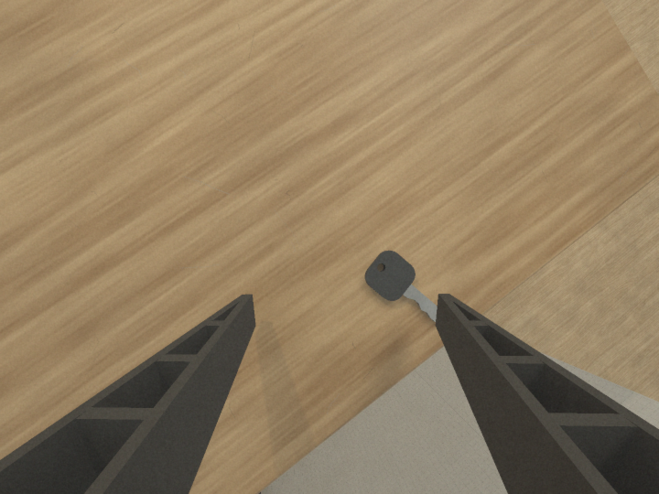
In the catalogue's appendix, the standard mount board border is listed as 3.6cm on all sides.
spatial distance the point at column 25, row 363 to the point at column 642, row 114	32cm.
